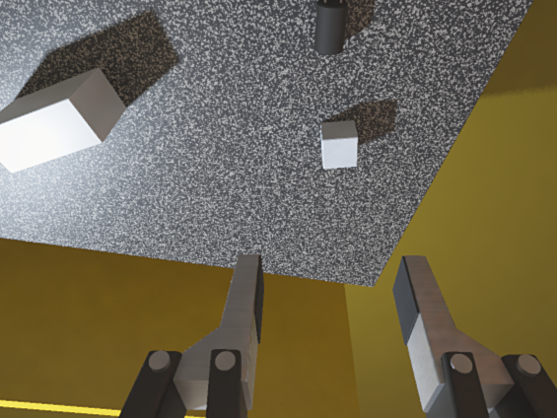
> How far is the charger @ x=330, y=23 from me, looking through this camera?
314 millimeters.
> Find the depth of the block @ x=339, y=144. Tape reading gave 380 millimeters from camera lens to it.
380 millimeters.
